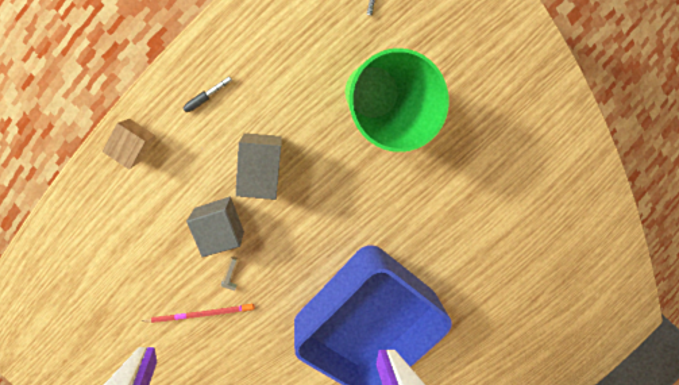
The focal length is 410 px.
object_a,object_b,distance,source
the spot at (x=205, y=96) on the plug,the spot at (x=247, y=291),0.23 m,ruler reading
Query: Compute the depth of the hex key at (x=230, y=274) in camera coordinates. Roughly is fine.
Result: 0.44 m
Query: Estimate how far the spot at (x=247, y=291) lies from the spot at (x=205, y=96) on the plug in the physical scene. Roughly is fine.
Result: 0.23 m
